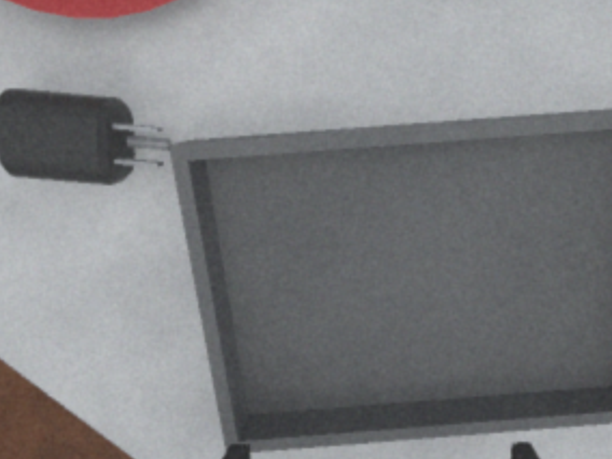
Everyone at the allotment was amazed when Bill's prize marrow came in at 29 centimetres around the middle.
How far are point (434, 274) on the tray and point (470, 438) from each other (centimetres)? 8.7 cm.
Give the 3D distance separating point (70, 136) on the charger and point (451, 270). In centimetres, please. 15.5 cm.
